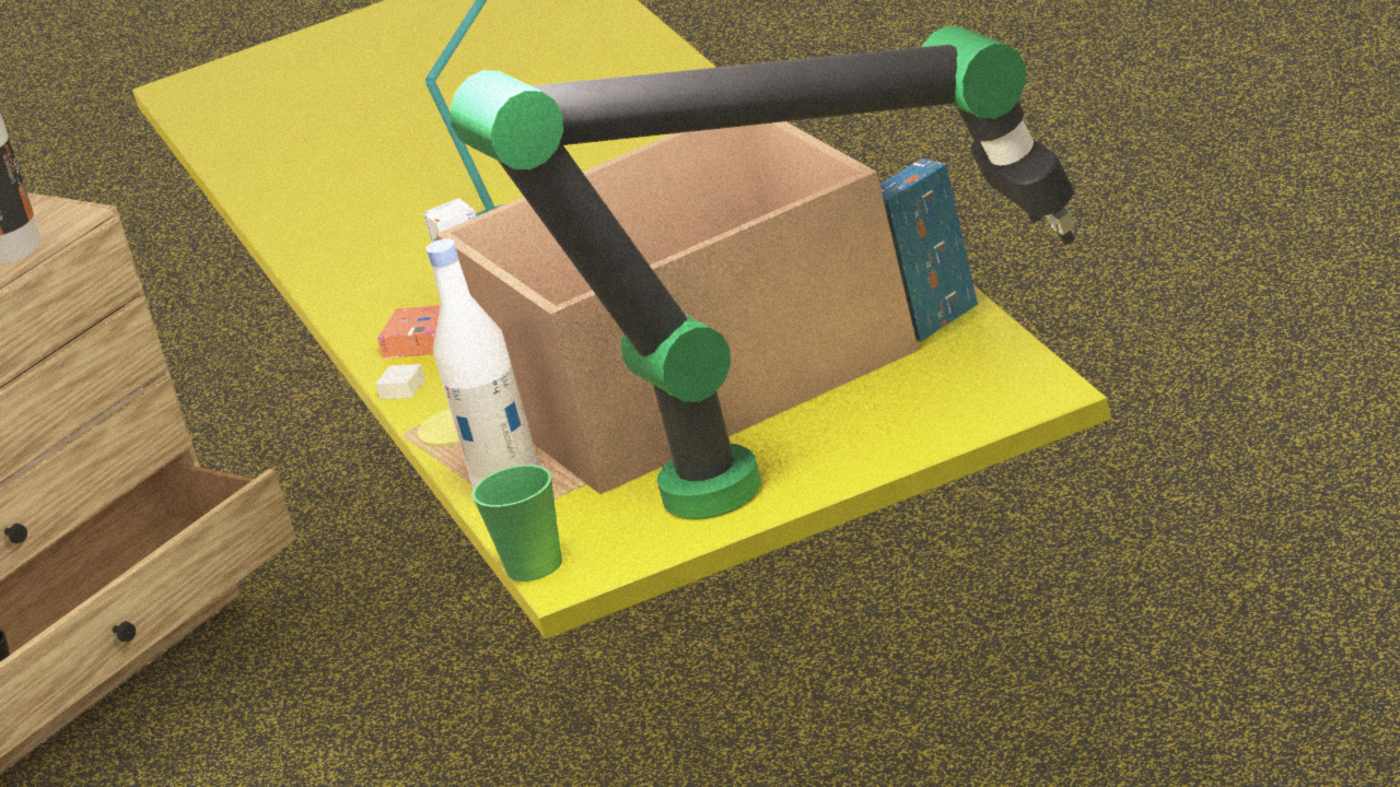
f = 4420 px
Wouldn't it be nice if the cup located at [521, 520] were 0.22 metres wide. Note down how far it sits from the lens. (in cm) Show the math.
Actual span ~ 7.1 cm
Edge pixels: (491, 537), (554, 509)
Span in pixels = sqrt((554 - 491)**2 + (537 - 509)**2) = 69 px
Depth = focal length * actual span / span in pixels = 4420 * 7.1 / 69 = 454.8 cm
